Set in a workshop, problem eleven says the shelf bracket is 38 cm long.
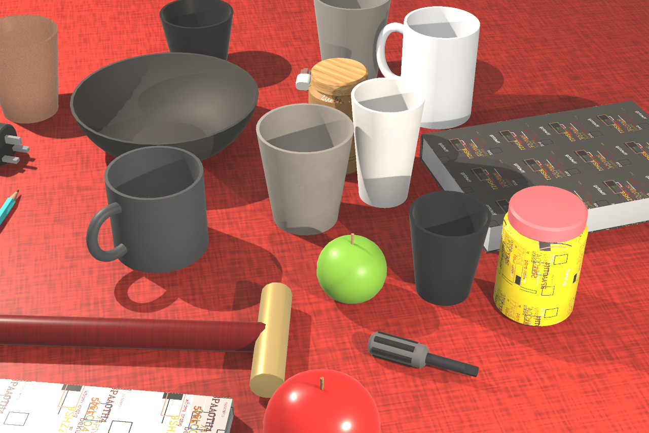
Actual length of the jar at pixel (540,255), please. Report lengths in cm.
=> 12 cm
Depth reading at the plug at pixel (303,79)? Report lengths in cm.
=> 121 cm
